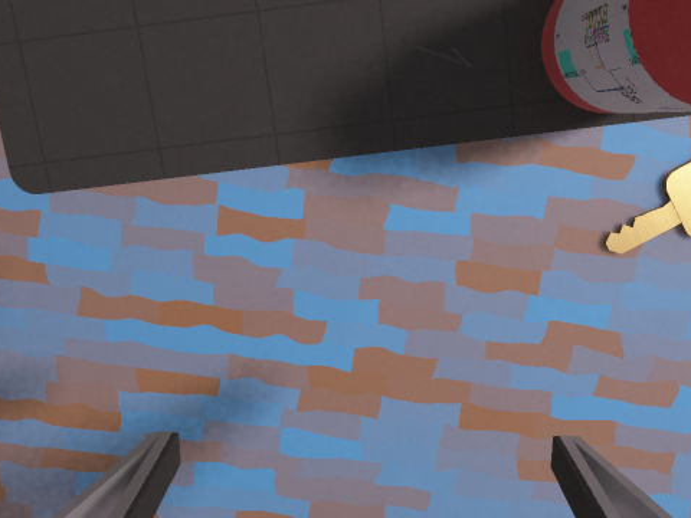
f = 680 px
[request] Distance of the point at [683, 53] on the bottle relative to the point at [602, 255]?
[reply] approx. 4.2 inches
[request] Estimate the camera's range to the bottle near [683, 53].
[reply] approx. 4.9 inches
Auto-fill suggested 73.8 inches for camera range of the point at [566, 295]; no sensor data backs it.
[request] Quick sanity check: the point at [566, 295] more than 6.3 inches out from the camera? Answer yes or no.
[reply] yes
